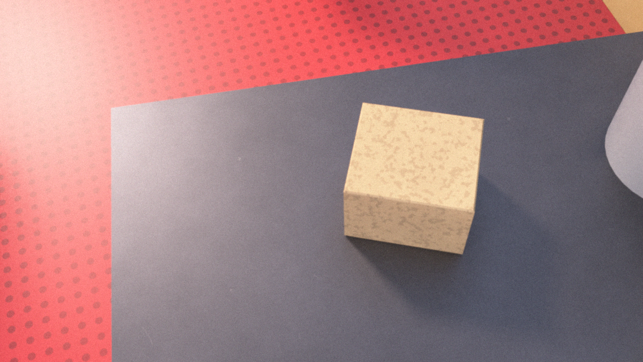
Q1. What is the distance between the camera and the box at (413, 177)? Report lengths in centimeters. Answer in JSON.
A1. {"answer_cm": 37.2}

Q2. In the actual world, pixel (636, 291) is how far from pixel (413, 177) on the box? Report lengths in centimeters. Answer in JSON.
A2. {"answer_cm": 13.6}

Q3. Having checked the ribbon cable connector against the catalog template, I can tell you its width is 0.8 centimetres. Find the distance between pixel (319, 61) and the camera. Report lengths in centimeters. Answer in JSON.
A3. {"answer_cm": 48.2}

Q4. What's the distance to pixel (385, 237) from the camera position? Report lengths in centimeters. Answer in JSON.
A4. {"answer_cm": 40.2}

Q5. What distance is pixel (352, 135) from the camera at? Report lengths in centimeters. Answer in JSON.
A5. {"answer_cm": 44.6}

